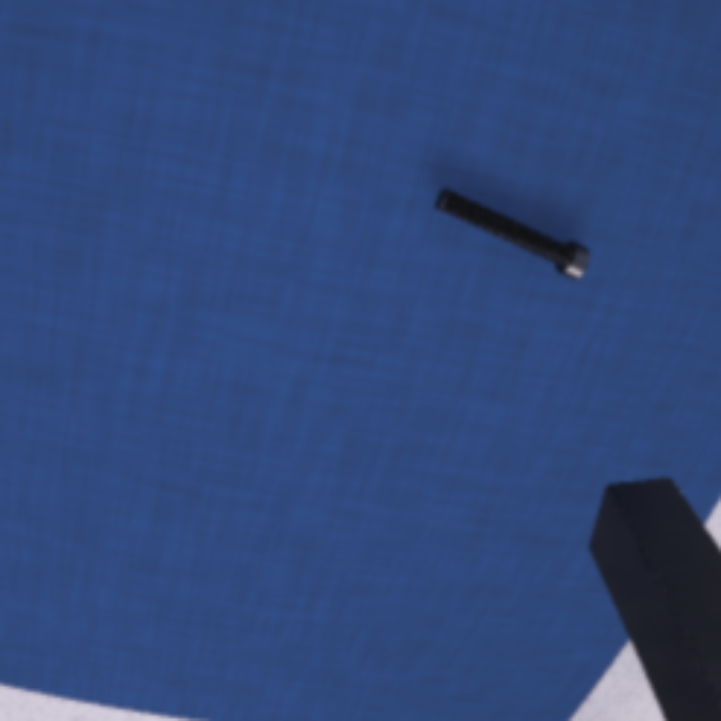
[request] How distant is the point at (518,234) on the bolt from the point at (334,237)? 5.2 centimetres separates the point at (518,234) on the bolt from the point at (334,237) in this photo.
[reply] 5.2 centimetres
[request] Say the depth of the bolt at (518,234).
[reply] 22.9 centimetres
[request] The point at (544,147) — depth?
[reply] 22.5 centimetres
